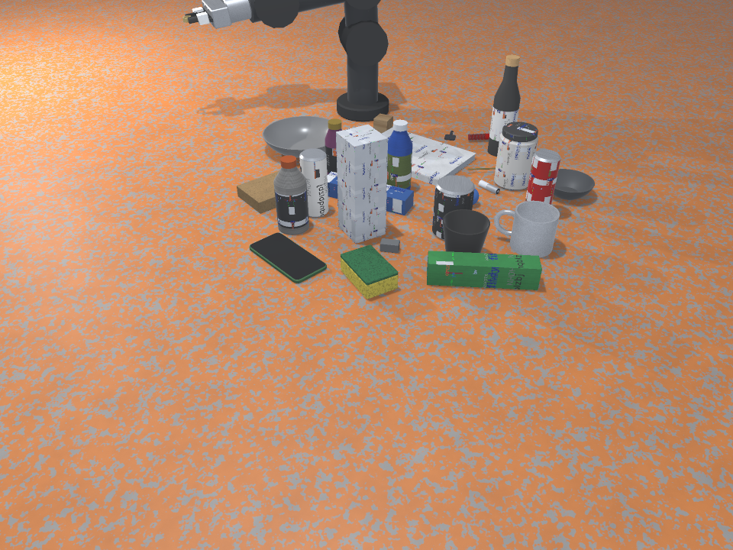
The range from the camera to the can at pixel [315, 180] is 1.249 m.
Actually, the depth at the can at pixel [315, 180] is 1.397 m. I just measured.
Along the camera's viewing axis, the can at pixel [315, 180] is 1.397 m out.
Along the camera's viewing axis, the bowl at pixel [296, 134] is 1.789 m out.
